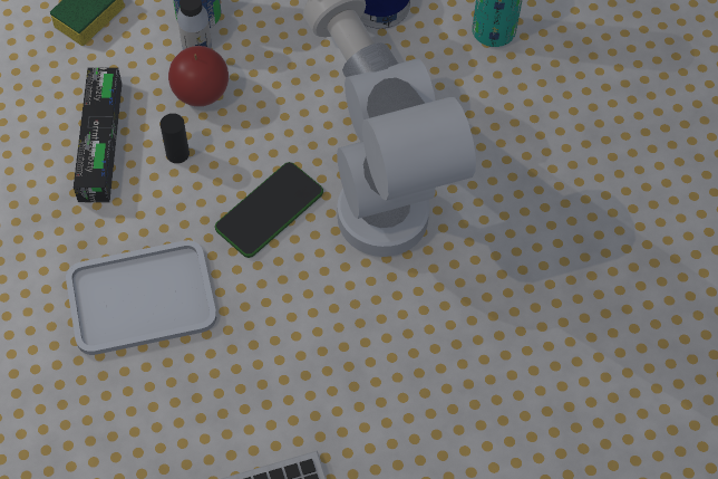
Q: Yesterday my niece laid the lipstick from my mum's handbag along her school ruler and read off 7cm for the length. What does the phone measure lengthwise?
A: About 14cm.
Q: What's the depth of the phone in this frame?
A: About 175cm.
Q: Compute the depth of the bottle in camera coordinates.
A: About 182cm.
